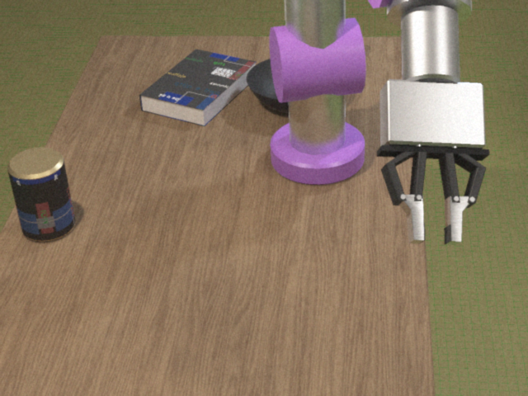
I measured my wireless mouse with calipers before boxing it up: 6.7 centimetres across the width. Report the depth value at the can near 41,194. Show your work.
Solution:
Physical size ≈ 7.2 cm
Edges: (15, 200), (69, 188)
Apparent size = √((69 - 15)² + (200 - 188)²) = 55 px
Focal length ≈ 980 px
Depth = focal length × physical size / apparent size = 980 × 7.2 / 55 = 128.3 cm
